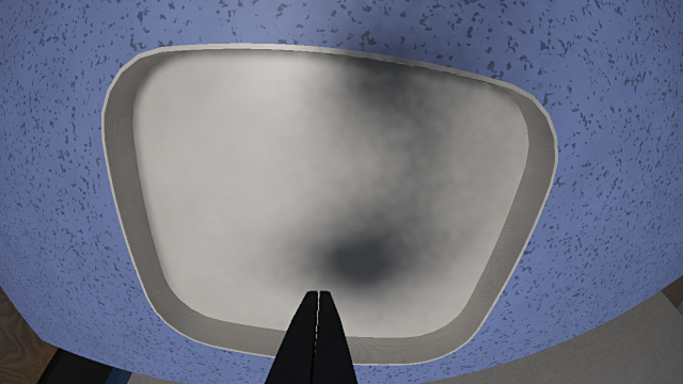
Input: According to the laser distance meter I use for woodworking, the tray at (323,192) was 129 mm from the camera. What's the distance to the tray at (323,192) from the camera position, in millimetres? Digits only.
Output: 129
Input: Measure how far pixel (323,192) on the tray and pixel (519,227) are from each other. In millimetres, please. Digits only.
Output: 96
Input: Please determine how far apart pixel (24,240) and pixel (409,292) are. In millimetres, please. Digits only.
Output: 339
